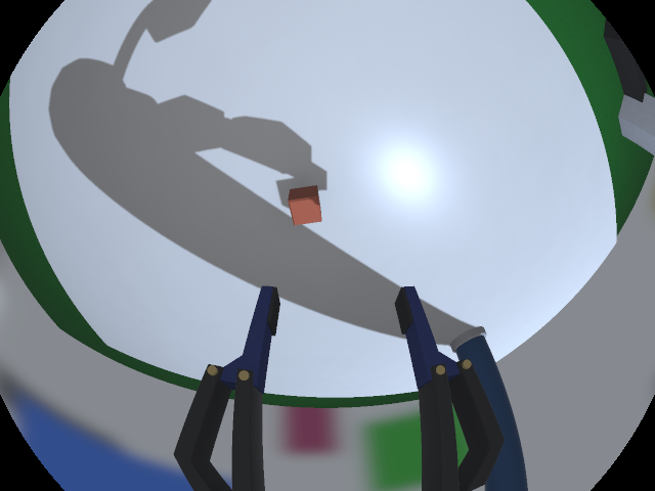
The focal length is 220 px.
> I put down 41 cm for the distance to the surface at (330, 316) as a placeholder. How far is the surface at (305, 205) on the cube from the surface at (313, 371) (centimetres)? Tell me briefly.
About 42 cm, straight-line.
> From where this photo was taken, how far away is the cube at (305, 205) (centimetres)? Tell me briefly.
About 16.2 cm.
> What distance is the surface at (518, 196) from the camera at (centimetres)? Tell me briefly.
Around 18.9 cm.
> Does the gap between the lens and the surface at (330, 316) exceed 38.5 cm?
Nope.
